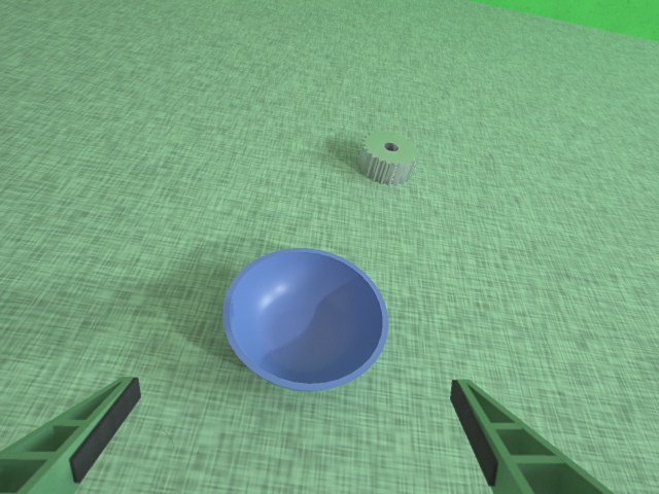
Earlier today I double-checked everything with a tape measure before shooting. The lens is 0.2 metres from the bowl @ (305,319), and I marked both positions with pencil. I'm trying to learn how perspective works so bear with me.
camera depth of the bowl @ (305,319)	0.2 metres.
